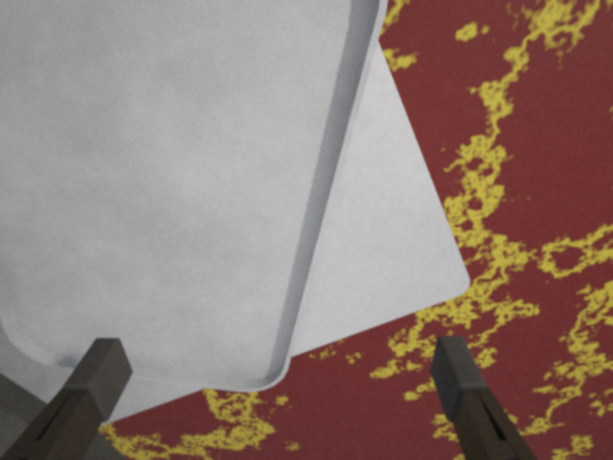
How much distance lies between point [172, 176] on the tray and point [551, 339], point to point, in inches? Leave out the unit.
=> 12.1
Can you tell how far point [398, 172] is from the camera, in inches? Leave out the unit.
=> 8.2
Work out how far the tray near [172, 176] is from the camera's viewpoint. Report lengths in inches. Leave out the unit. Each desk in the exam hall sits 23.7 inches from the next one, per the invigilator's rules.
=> 8.1
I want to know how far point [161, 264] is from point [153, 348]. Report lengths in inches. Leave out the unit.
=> 3.4
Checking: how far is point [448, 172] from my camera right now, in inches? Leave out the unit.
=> 8.3
